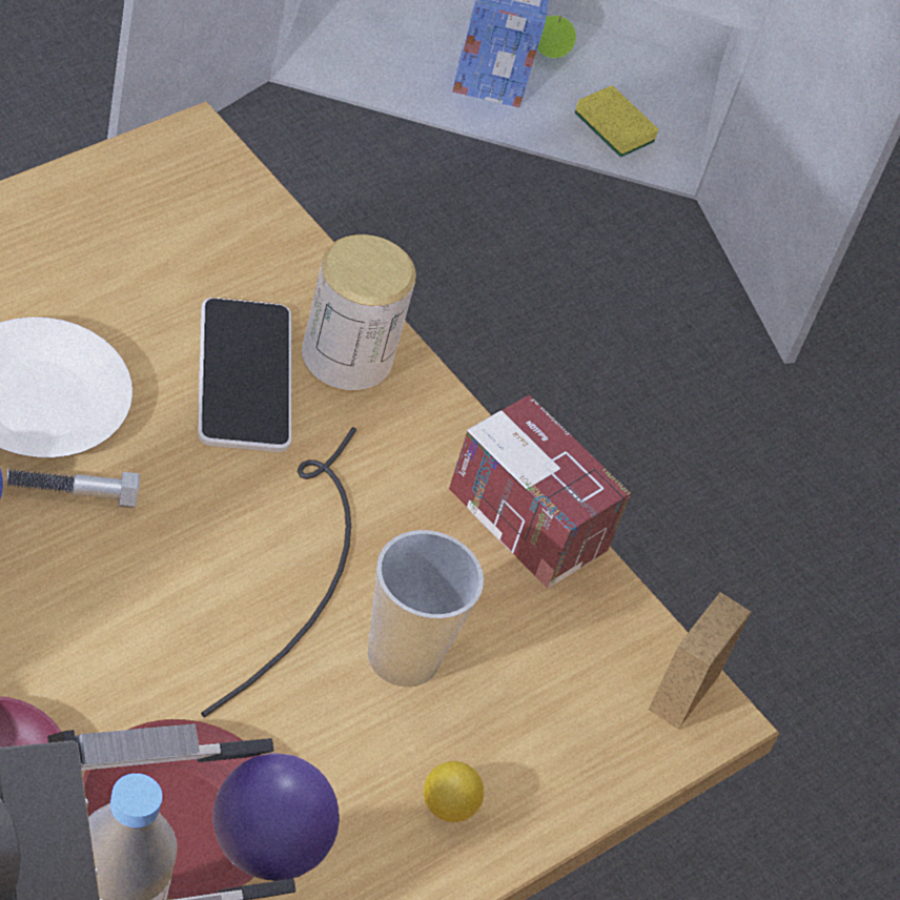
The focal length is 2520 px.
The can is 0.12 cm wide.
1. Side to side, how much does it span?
It looks closer to 7 cm, so I'd double-check that 0.12 cm.
